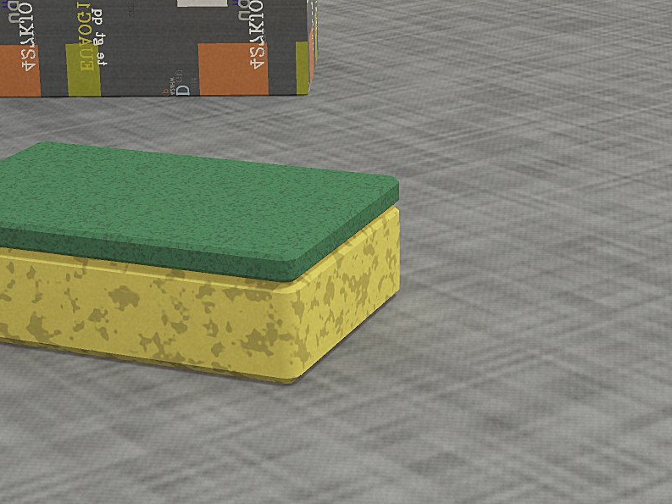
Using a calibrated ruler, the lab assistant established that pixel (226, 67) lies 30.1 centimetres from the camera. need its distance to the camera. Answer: 30.1 centimetres.
